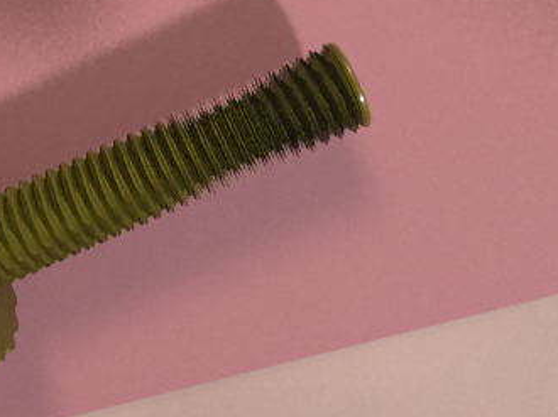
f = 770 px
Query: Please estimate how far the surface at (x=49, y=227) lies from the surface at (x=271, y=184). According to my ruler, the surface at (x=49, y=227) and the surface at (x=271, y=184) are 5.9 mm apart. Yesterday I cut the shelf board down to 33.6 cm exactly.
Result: 5.9 mm can't be right. It looks like about 5.9 cm.
